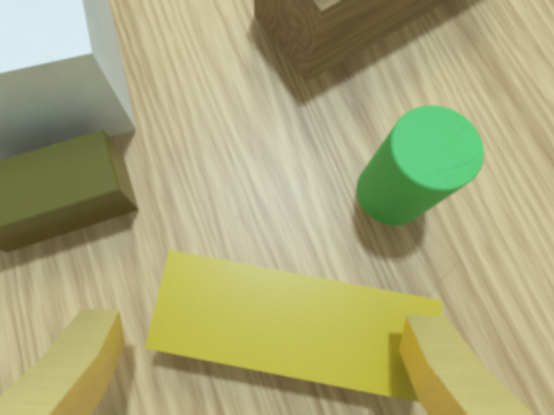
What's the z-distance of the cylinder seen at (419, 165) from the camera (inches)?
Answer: 4.2 in
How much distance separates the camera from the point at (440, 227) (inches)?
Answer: 5.5 in
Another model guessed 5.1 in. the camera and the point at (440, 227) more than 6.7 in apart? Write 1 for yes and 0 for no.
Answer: 0
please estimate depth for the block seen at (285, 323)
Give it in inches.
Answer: 4.4 in
